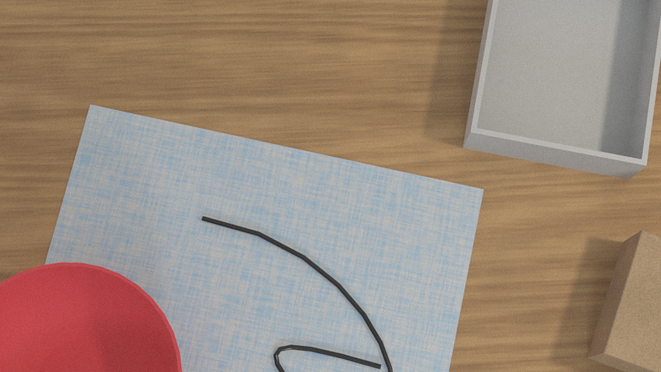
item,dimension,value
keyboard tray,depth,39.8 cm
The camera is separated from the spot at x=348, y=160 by 94.3 cm.
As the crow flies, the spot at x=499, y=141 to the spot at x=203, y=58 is 27.7 cm.
